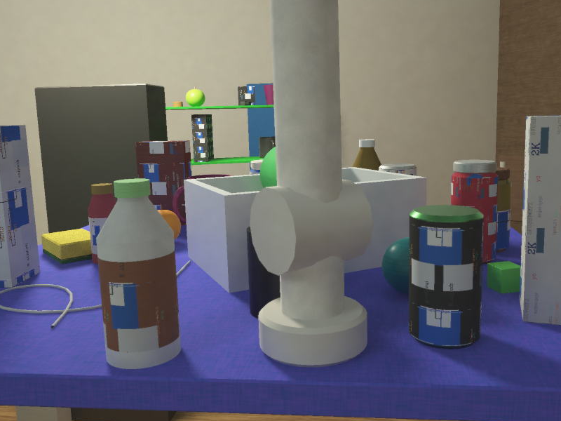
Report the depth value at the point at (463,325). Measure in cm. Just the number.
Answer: 47.4
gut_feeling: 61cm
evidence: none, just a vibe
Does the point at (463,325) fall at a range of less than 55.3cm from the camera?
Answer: Yes.
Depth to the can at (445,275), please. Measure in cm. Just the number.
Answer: 46.6
